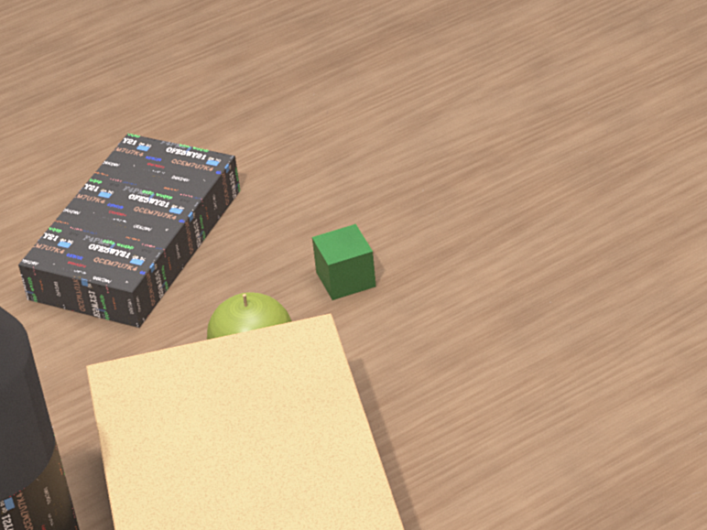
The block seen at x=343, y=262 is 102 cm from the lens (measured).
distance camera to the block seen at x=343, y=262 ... 102 cm.
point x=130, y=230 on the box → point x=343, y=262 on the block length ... 13 cm.
